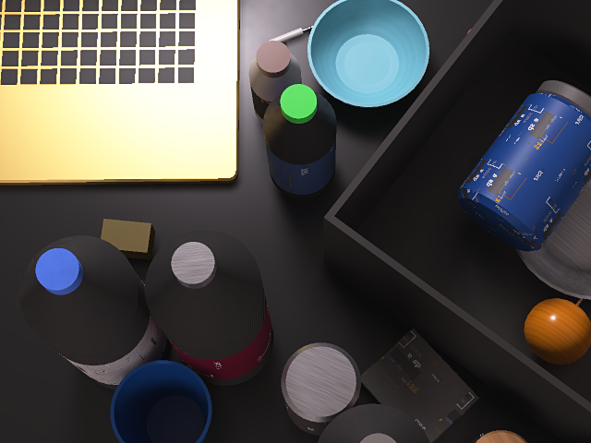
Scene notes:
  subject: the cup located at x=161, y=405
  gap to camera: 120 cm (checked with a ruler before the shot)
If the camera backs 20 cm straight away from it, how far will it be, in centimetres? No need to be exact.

140 cm.

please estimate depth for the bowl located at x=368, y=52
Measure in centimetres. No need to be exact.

129 cm.

